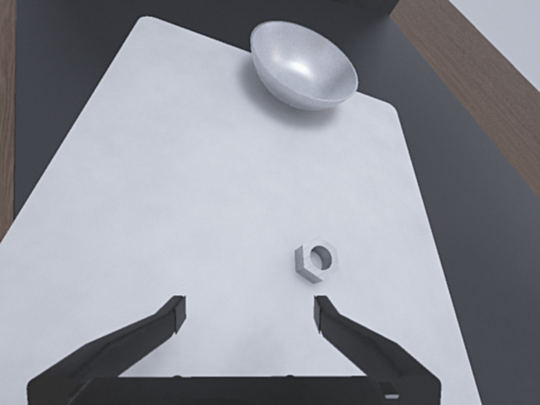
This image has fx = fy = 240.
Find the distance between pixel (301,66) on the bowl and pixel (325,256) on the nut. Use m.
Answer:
0.32 metres
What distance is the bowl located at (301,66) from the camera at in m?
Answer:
0.4 metres
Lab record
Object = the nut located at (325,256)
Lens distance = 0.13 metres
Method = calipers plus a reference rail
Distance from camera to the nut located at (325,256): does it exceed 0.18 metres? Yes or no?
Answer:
no
